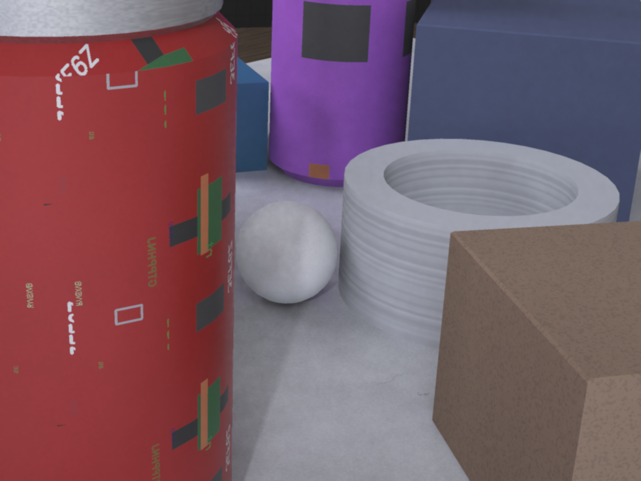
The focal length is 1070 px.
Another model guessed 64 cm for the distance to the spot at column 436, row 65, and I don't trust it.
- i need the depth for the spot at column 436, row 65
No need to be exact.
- The spot at column 436, row 65 sits about 48 cm away.
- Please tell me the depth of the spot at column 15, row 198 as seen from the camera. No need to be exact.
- Looks like 22 cm.
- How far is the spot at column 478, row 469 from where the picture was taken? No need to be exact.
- Somewhere near 31 cm.
